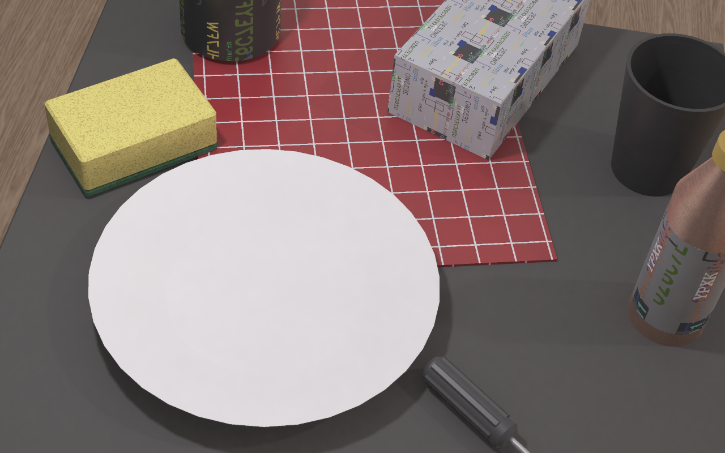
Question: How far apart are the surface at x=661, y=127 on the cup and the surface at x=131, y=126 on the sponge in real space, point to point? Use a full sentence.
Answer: From the surface at x=661, y=127 on the cup to the surface at x=131, y=126 on the sponge it is 15.6 in.

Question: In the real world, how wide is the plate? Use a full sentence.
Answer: The physical width of the plate comes out to 9.6 in.

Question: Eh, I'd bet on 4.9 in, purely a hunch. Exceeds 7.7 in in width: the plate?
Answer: yes

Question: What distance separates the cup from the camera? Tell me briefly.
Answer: The camera is separated from the cup by 35.4 in.

